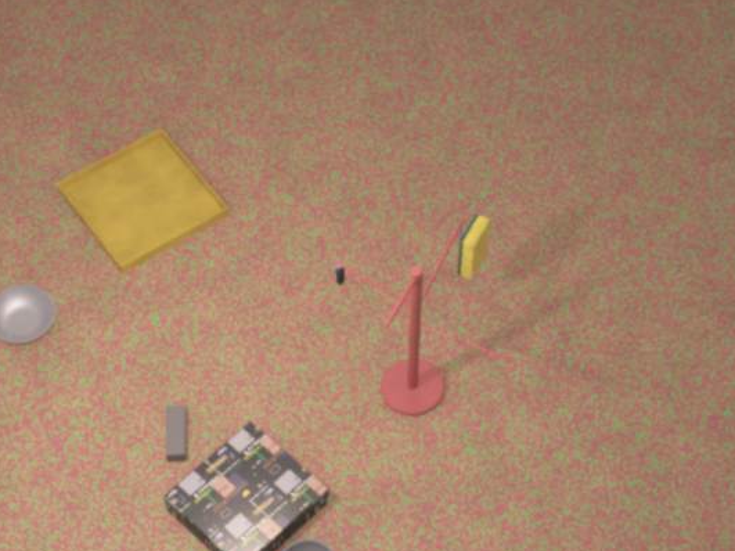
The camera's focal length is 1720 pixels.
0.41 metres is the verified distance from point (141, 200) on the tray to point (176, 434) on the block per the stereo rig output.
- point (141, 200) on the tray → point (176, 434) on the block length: 0.41 metres
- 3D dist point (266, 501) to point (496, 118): 0.75 metres
